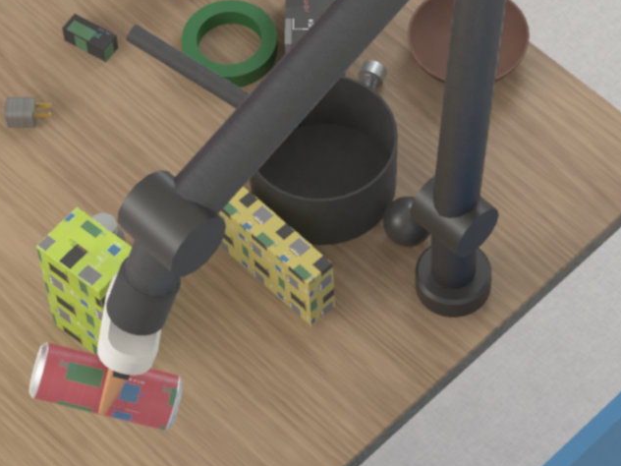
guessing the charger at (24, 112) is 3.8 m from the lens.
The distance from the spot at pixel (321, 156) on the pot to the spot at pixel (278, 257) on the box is 0.2 m.
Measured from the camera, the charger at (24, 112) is 3 m away.
